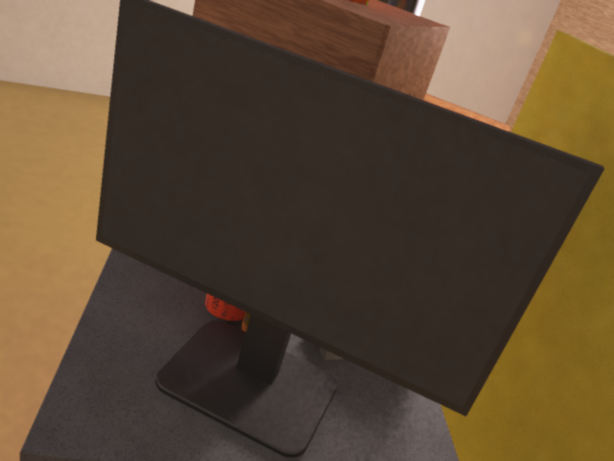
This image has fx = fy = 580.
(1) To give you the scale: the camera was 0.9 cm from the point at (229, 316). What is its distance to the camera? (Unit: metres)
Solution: Roughly 0.903 m. The 0.9 cm figure must have the wrong number or unit.
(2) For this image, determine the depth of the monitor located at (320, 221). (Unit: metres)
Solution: 0.666 m.
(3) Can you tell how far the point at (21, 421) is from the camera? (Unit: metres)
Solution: 1.586 m.
